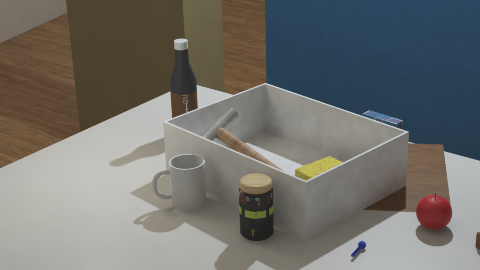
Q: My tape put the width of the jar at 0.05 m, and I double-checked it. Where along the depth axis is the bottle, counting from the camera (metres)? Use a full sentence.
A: The depth of the bottle is 1.66 m.
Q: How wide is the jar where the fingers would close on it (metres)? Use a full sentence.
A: In reality, the jar is 0.05 m wide.
